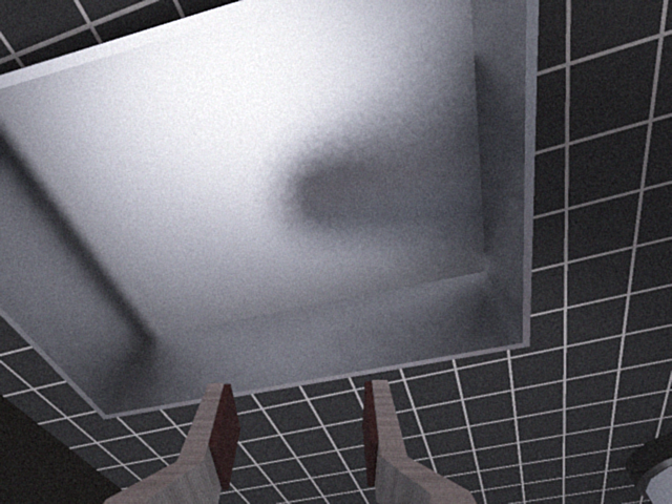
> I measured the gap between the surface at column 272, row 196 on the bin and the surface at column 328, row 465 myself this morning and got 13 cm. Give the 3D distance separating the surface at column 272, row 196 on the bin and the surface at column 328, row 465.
It comes to 13 cm.
